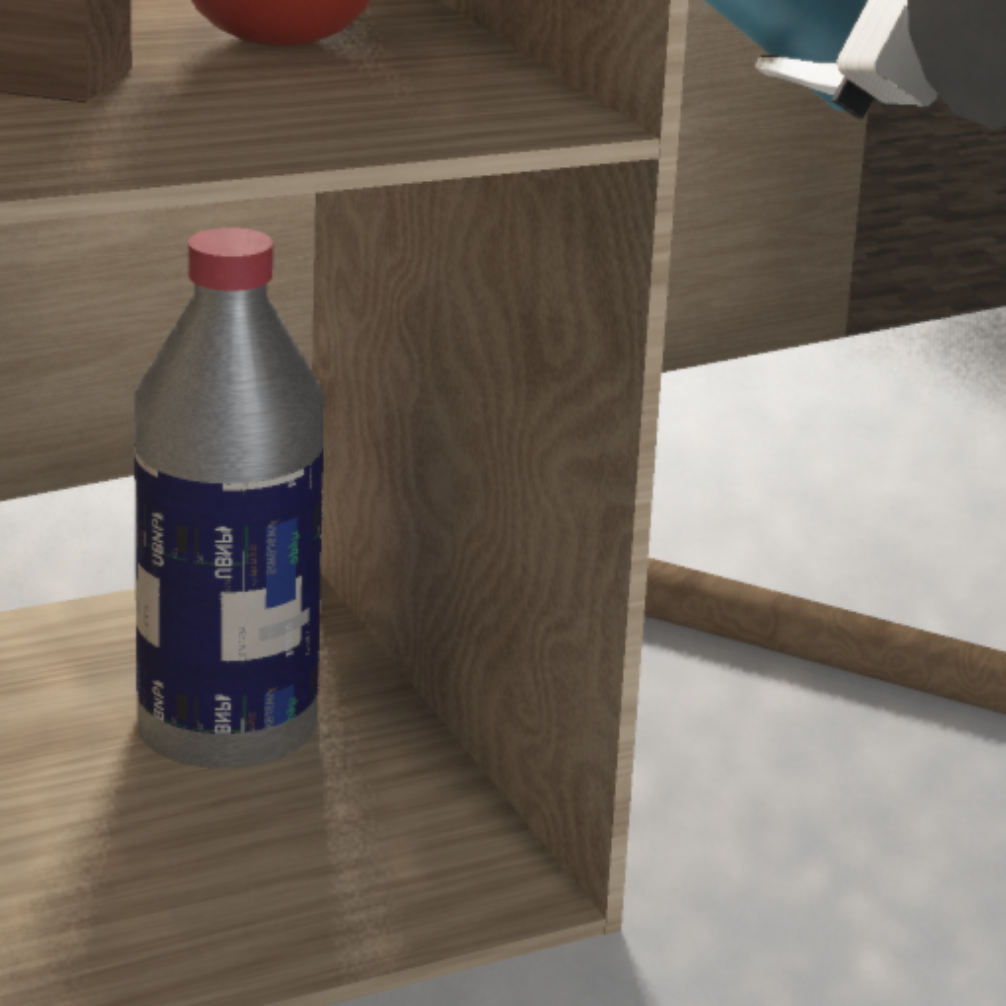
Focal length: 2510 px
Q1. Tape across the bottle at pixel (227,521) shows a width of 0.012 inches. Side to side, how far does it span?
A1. That 0.012 inches doesn't fit this picture. I'd estimate 2.6 inches.

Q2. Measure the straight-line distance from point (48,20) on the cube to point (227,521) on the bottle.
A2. 8.8 inches

